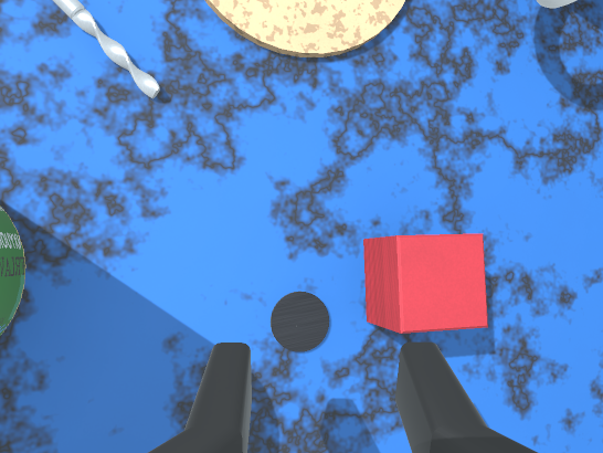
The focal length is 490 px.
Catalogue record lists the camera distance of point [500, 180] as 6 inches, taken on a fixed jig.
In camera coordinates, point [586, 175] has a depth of 6.3 inches.
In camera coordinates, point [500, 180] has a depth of 6 inches.
